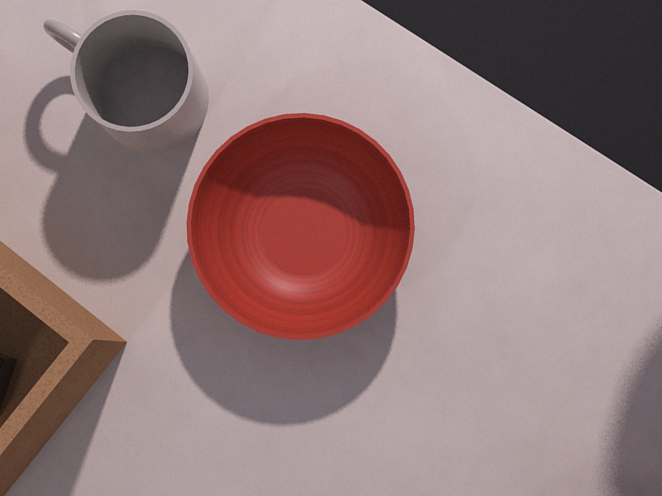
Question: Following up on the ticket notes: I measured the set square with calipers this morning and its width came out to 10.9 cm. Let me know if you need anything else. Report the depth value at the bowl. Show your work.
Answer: Actual size ≈ 14.9 cm
Edge pixels: (199, 176), (402, 277)
Size in the image = sqrt((402 - 199)^2 + (277 - 176)^2) = 227 px
Focal length ≈ 1340 px
Distance = focal length * actual size / size in the image = 1340 * 14.9 / 227 = 88.0 cm
